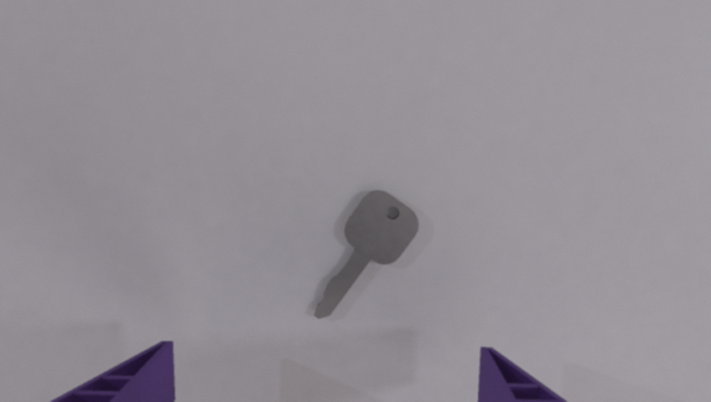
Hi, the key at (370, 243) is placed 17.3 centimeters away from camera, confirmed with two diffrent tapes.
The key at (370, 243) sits 17.3 centimeters from the camera.
